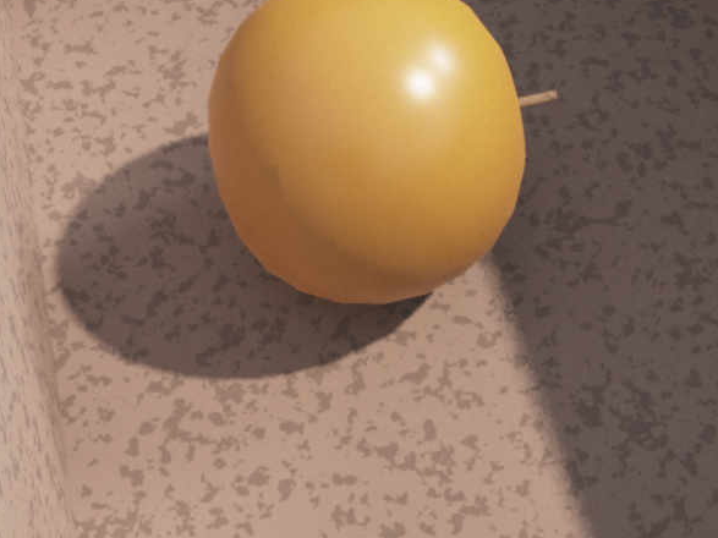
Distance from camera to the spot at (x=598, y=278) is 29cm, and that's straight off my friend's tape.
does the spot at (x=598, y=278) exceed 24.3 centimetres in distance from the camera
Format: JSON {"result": true}
